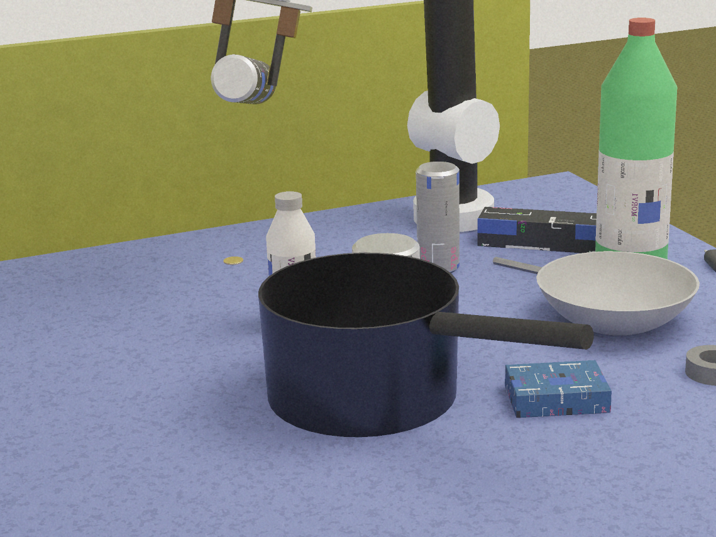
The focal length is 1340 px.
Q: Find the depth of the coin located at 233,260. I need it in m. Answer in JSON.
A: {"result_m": 1.73}
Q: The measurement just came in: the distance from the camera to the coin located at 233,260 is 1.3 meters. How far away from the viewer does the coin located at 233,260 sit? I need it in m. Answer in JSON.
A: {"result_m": 1.3}
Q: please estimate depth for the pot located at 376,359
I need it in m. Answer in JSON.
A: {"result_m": 0.94}
